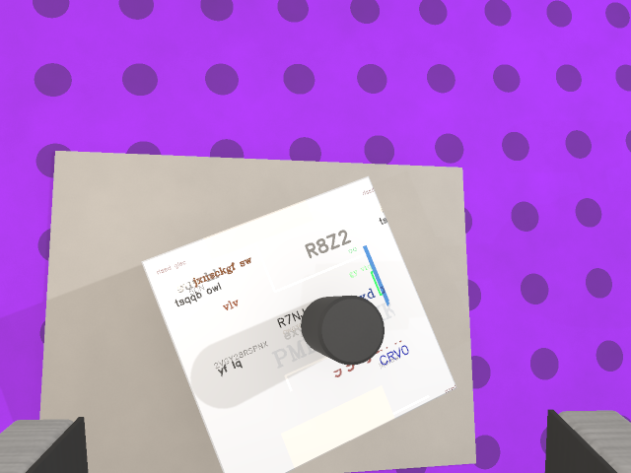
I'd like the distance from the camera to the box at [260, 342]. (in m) Estimated at 0.258 m.
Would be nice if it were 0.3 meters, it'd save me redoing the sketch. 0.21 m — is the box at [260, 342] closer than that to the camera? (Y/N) N
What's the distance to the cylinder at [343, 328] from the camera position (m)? Depth: 0.216 m.
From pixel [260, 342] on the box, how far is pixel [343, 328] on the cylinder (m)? About 0.06 m apart.
